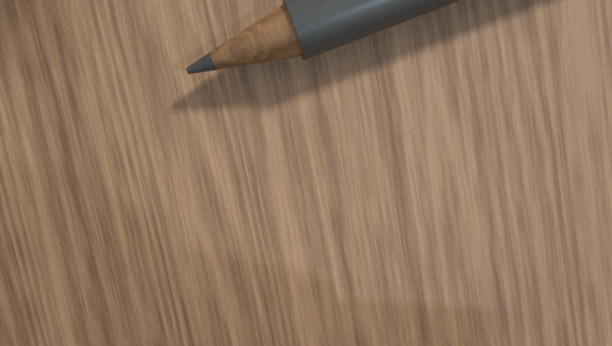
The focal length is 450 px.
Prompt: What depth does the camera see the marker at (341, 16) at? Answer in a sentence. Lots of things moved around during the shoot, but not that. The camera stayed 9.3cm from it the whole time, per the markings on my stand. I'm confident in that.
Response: Seen from the camera, the marker at (341, 16) lies at a depth of 9.3cm.

